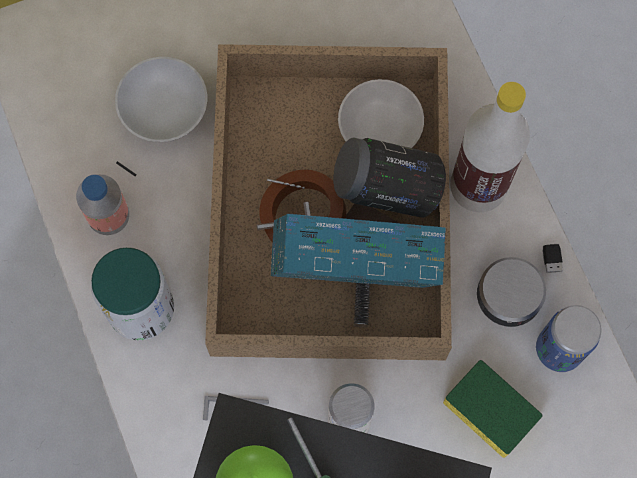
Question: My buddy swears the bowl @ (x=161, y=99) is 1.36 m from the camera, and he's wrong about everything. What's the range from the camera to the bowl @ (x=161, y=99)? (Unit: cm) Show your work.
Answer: Physical size ≈ 12.2 cm
Endpoints: (115, 95), (206, 103)
Size in the image = √((206 − 115)² + (103 − 95)²) = 91 px
Focal length ≈ 1270 px
Distance = focal length × physical size ÷ size in the image = 1270 × 12.2 ÷ 91 = 170.3 cm
